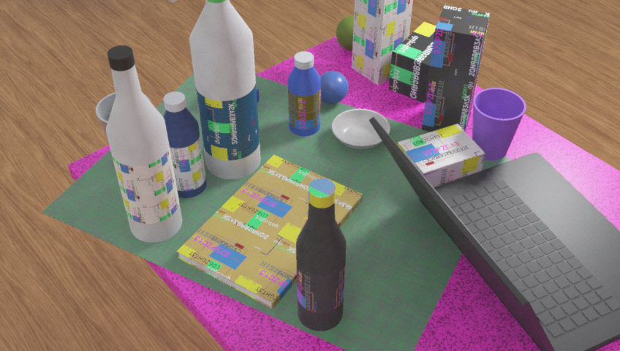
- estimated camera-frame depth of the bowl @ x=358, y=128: 124.2 cm
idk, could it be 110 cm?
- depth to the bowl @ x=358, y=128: 124.2 cm
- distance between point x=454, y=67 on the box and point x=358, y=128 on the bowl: 19.4 cm
